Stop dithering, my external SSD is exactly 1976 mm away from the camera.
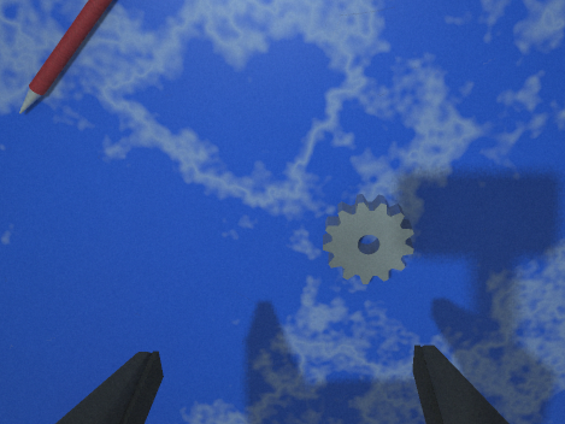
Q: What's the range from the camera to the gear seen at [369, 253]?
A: 239 mm
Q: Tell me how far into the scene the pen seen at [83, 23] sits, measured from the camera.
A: 212 mm
